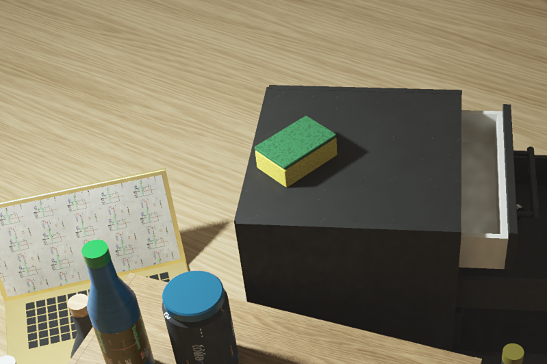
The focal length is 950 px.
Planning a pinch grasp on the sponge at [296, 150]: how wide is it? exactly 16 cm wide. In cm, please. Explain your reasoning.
Actual size = 16.0 cm (from the question)
There's nothing to calculate: the width is 16.0 cm.
